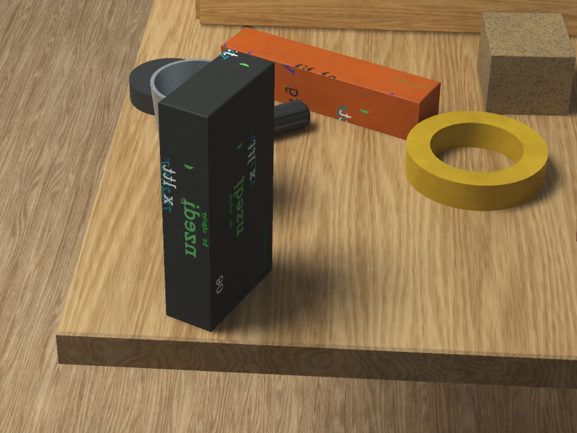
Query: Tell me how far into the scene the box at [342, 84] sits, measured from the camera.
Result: roughly 1250 mm
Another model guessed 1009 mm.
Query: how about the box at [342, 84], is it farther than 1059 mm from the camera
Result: yes
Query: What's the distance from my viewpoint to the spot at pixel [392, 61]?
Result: roughly 1360 mm
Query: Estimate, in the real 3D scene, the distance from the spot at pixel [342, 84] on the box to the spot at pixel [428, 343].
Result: roughly 306 mm
